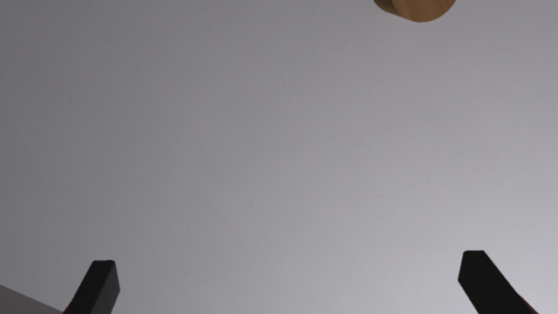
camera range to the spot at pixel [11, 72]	376 mm
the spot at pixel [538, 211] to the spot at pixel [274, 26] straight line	326 mm
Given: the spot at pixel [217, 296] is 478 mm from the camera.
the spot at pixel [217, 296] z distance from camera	478 mm
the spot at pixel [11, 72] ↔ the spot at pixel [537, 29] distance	448 mm
